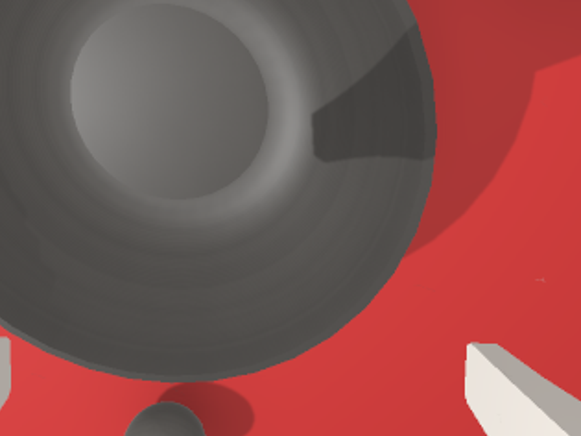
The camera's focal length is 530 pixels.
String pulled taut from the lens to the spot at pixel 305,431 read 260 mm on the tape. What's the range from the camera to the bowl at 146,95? 184 mm from the camera.
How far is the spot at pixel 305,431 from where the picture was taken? The depth is 260 mm.
